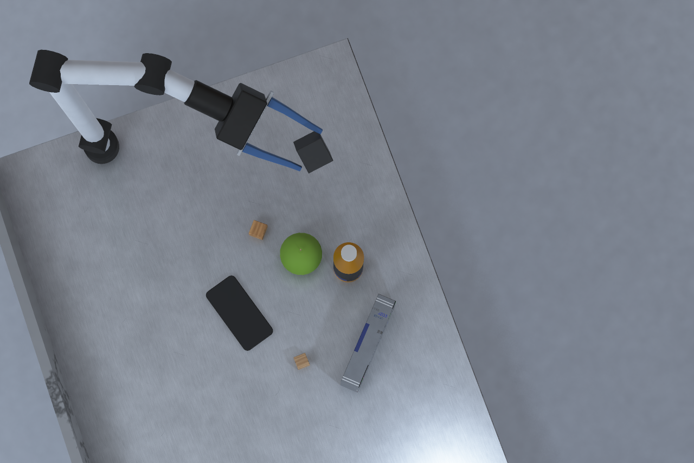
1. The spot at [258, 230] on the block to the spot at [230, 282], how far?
Straight-line distance, the spot at [258, 230] on the block to the spot at [230, 282]: 0.12 m.
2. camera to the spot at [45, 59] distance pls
The spot at [45, 59] is at a depth of 2.69 m.
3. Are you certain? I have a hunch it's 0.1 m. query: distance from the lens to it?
The depth of the spot at [45, 59] is 2.69 m.
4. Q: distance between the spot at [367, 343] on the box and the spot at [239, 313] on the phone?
Measured point to point, the spot at [367, 343] on the box and the spot at [239, 313] on the phone are 0.27 m apart.
